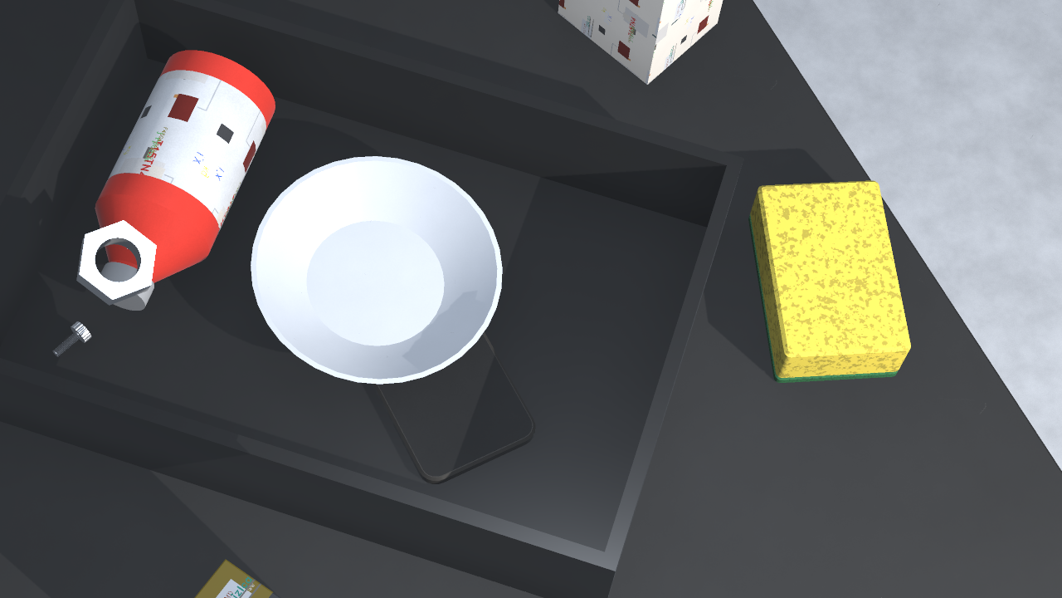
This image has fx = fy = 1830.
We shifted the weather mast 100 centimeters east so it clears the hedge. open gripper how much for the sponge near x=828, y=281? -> 7.9 centimeters
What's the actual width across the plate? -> 14.2 centimeters
